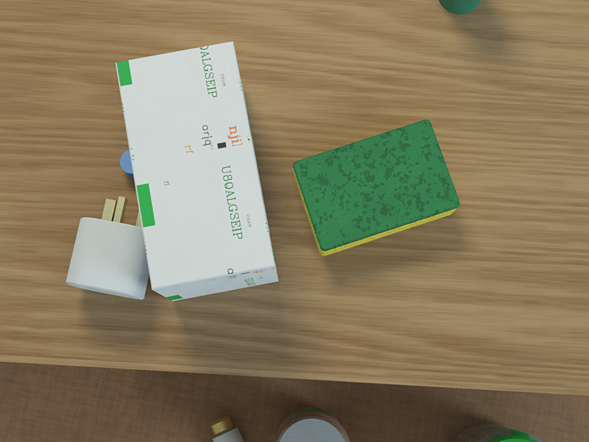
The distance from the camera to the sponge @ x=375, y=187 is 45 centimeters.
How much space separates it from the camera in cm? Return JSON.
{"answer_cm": 45}

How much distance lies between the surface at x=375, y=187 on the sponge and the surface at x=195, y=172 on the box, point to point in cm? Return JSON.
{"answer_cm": 9.6}

